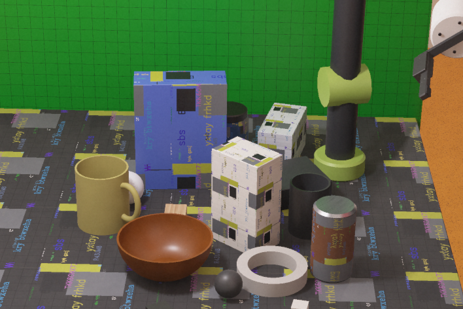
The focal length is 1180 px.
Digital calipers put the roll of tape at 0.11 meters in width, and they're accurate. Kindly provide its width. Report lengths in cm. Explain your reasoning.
True span ~ 11.0 cm (given)
No estimate is needed, so the answer is 11.0 cm.
